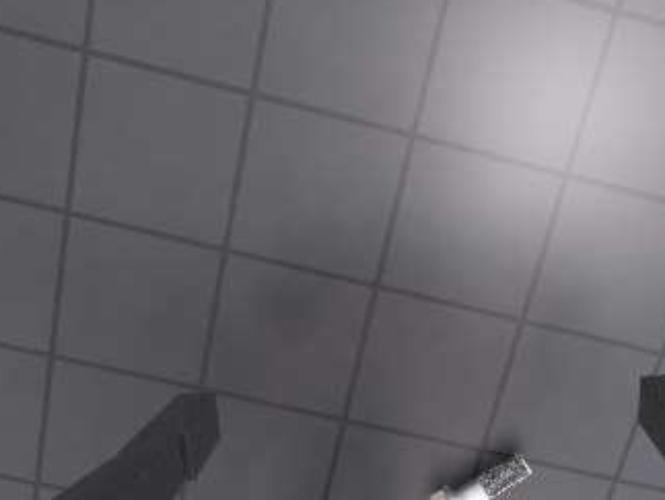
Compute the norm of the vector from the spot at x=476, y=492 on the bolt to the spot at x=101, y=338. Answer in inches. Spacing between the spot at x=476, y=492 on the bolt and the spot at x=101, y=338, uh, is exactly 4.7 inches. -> 4.7 inches, as you mentioned.
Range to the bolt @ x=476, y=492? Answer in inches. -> The depth is 6.3 inches.
